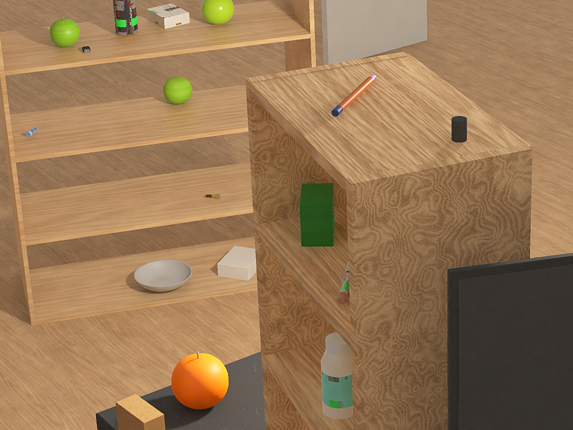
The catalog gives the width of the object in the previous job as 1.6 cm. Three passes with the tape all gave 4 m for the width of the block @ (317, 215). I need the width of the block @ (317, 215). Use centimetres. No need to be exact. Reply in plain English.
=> Roughly 4 cm. The 4 m figure must have the wrong number or unit.
